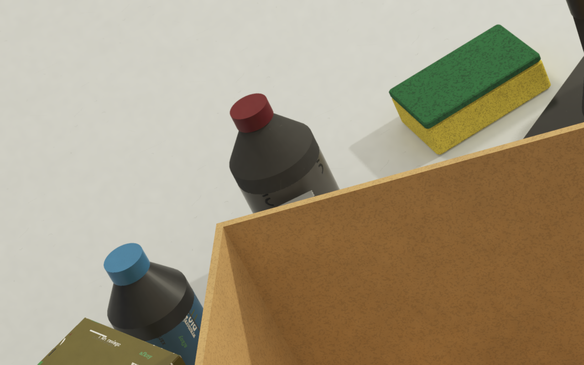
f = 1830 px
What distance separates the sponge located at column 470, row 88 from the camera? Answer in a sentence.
That's 1456 millimeters.
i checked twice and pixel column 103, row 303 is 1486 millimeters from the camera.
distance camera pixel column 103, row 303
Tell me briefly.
Depth: 1486 millimeters.
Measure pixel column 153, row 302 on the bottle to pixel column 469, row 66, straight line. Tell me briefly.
Straight line: 359 millimeters.
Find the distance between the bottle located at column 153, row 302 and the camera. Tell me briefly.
Depth: 1284 millimeters.
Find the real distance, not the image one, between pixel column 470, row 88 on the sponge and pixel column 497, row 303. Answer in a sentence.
I get 357 millimeters.
